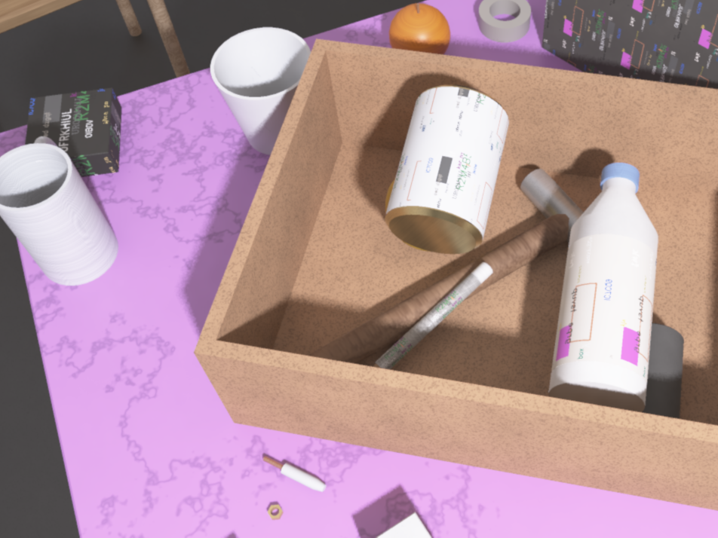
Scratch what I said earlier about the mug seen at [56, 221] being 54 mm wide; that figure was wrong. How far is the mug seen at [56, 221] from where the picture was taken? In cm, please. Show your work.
True size ≈ 6.5 cm
Endpoints: (19, 239), (86, 189)
Size in pixels = √((86 - 19)² + (239 - 189)²) = 84 px
Focal length ≈ 870 px
Distance = focal length · true size / size in pixels = 870 · 6.5 / 84 = 67.3 cm
